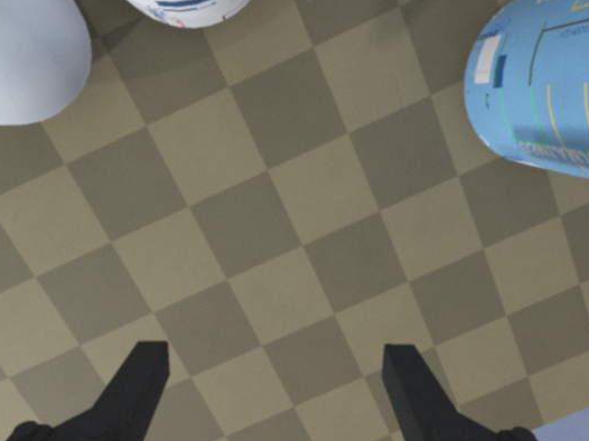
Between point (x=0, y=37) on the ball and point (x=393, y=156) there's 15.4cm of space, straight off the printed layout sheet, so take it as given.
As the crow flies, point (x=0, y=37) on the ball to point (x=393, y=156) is 15.4cm.
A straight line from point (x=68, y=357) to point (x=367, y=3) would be 21.4cm long.
